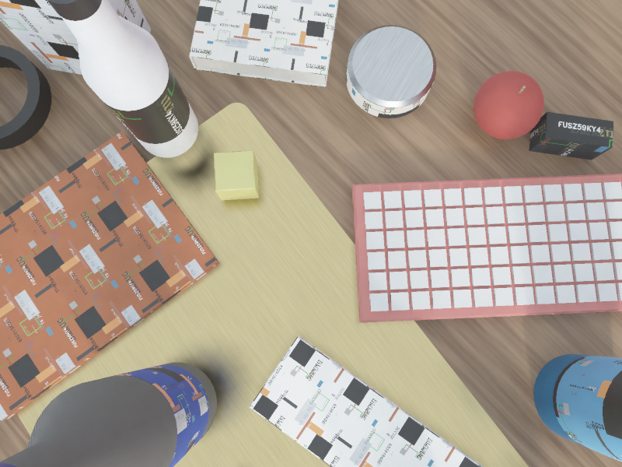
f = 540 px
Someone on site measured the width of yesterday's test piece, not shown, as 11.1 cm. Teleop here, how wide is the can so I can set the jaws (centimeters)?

8.4

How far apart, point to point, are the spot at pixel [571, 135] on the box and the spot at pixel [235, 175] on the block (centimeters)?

31.1

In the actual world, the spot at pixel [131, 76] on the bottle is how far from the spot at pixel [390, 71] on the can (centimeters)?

24.4

